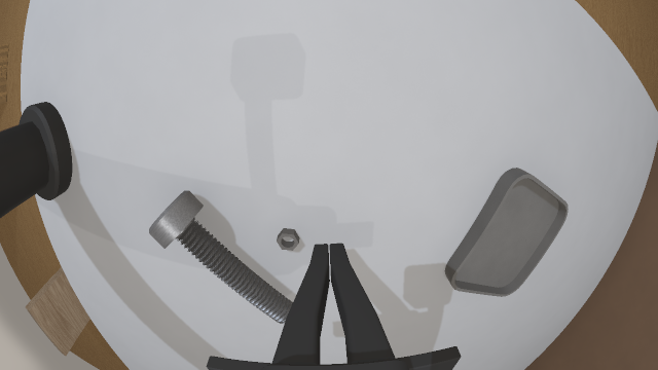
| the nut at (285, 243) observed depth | 162 millimeters |
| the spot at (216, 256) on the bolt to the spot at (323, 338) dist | 143 millimeters |
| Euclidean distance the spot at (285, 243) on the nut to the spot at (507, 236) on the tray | 181 millimeters |
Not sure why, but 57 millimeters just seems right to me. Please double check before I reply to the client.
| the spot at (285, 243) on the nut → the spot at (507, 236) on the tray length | 181 millimeters |
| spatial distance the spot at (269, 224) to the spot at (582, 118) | 281 millimeters |
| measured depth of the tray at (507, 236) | 172 millimeters |
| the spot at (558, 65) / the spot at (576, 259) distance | 260 millimeters |
